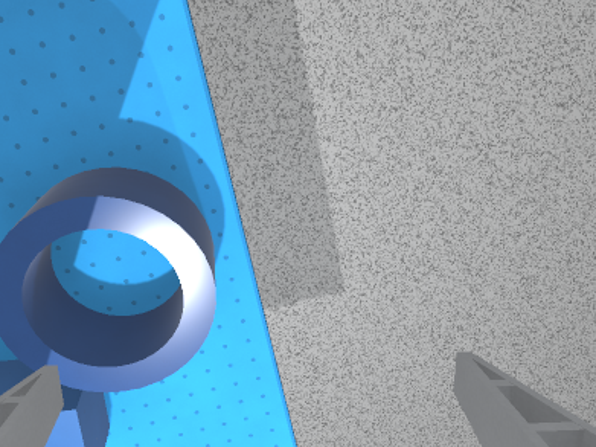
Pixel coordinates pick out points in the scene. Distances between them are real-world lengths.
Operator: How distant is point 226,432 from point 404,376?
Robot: 95 cm.
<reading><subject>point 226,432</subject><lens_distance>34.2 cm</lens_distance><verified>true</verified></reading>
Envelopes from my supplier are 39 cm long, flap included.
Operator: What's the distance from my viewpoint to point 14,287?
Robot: 22.8 cm.
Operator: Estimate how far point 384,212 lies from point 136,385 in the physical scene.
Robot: 84 cm.
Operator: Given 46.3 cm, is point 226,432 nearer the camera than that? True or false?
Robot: True.
